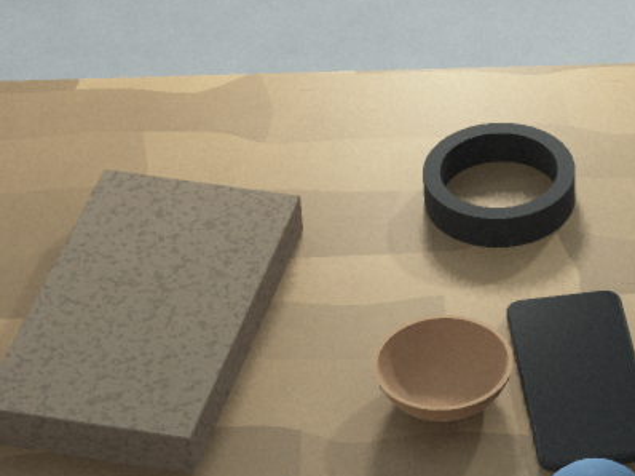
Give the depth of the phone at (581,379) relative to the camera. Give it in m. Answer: 1.91 m.
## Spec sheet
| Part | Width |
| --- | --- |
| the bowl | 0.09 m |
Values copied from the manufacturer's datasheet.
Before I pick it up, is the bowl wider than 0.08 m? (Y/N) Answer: Y.
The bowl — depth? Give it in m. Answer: 2.11 m.
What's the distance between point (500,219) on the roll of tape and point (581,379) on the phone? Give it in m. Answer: 0.16 m.
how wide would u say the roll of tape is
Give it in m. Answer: 0.11 m.
